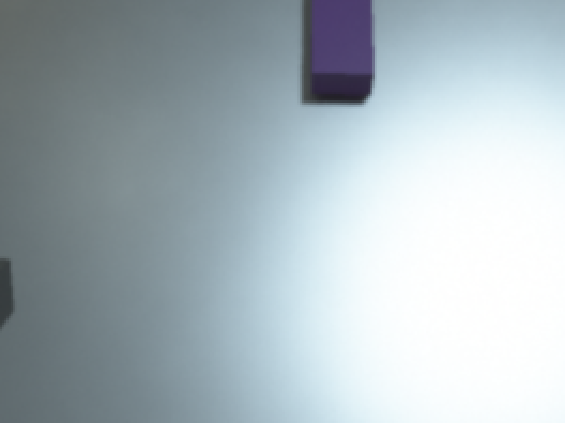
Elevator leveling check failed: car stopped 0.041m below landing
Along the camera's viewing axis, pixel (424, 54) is 0.404m out.
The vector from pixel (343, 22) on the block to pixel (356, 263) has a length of 0.108m.
